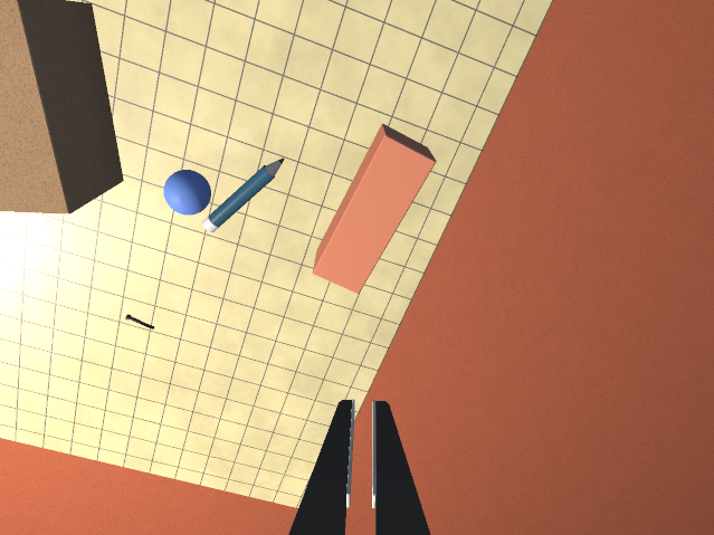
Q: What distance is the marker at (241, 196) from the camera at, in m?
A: approximately 0.457 m
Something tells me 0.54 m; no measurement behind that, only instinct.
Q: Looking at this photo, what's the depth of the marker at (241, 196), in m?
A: approximately 0.457 m
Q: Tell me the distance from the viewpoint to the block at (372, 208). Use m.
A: approximately 0.417 m
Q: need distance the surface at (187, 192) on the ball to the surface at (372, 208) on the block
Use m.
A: approximately 0.17 m
